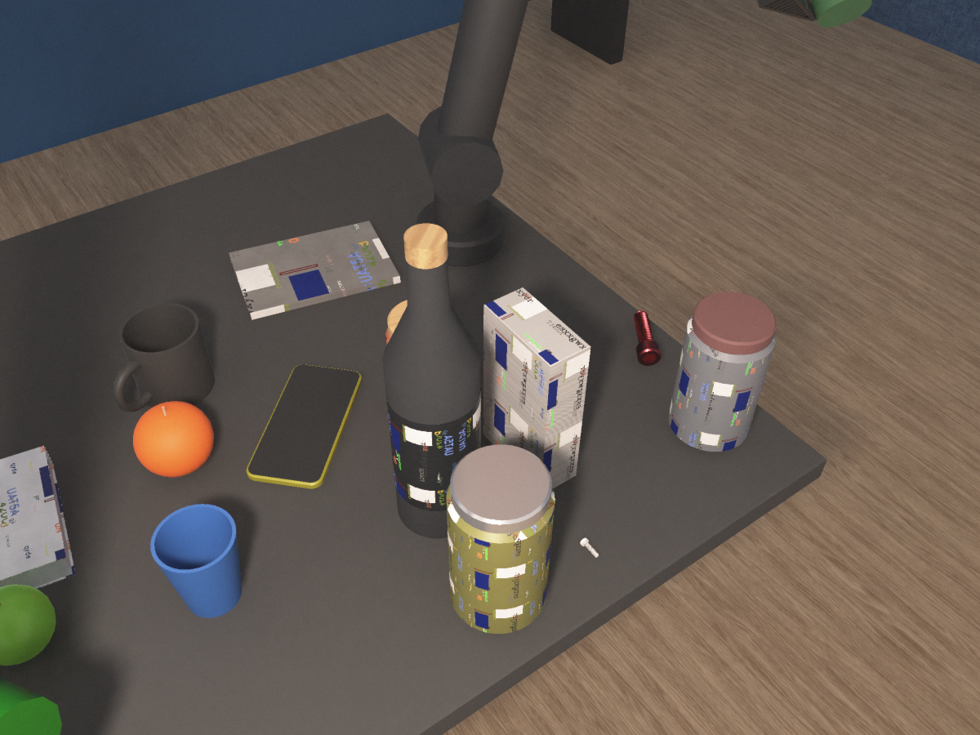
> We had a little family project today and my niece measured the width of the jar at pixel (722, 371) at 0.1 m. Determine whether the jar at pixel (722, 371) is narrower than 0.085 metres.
no
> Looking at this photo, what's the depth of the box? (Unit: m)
1.012
